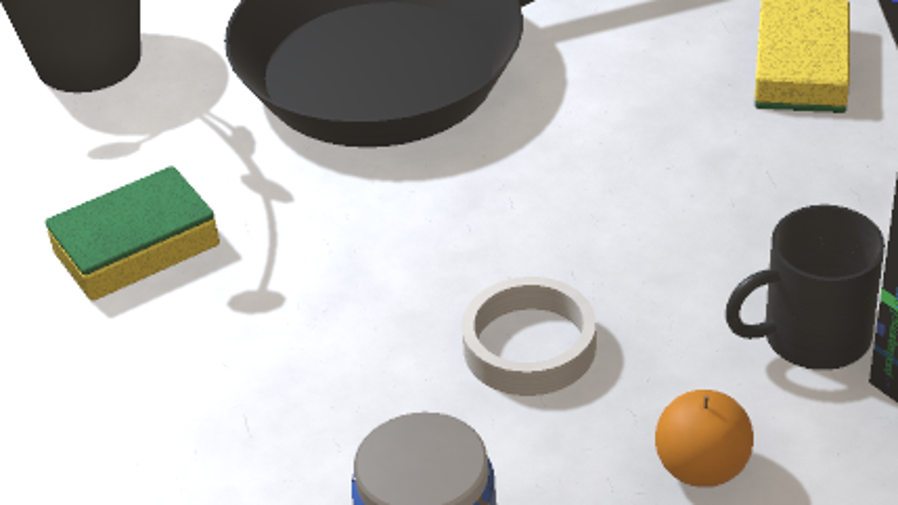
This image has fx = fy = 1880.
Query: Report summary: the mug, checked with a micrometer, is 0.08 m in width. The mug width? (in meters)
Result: 0.08 m.
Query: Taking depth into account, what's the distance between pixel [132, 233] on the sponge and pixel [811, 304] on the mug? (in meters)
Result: 0.48 m.
